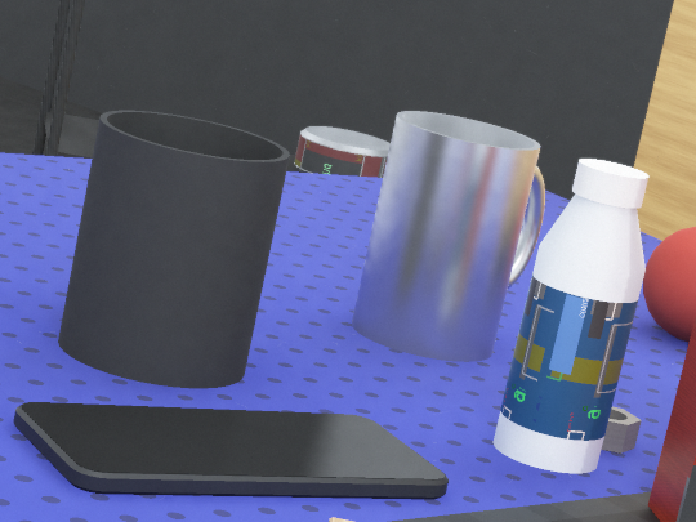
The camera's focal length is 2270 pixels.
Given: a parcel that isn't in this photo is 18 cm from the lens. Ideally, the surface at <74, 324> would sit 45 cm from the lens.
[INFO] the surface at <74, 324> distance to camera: 97 cm
